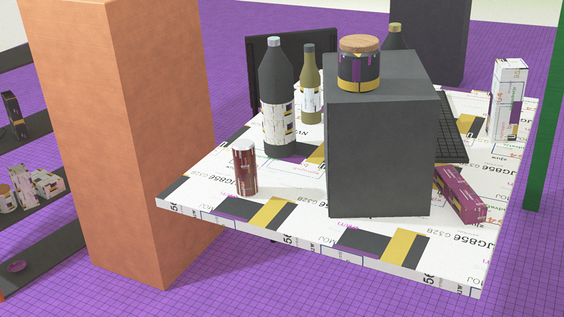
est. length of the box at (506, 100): 0.22 m
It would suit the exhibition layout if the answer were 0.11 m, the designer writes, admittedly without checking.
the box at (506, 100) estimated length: 0.22 m
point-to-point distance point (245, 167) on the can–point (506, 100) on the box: 0.69 m
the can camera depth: 1.27 m
